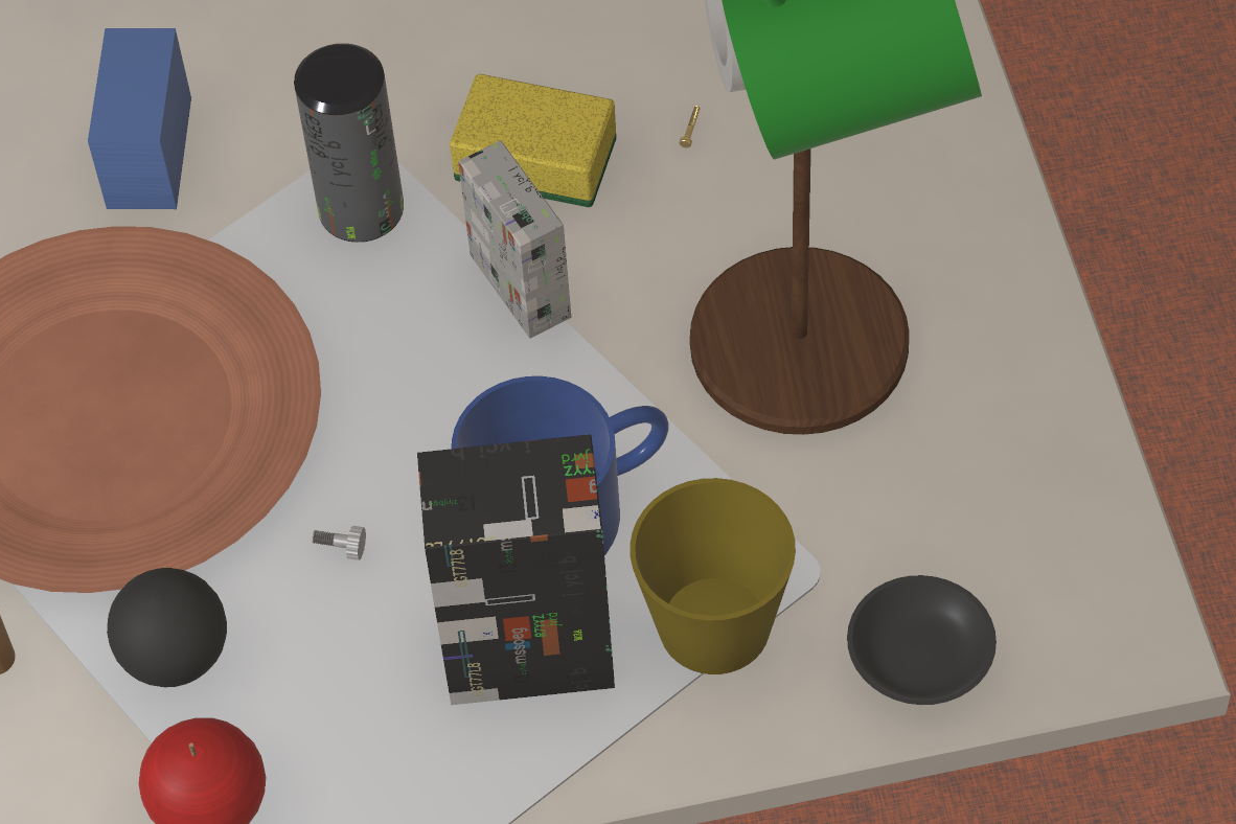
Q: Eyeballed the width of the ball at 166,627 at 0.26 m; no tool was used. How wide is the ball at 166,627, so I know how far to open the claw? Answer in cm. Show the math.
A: Distance from the camera ≈ 182.0 cm
Edges: (124, 669), (208, 586)
Size in the image = √((208 - 124)² + (669 - 586)²) = 118 px
Focal length ≈ 3290 px
True size = distance from the camera · size in the image / focal length = 182.0 · 118 / 3290 = 6.5 cm
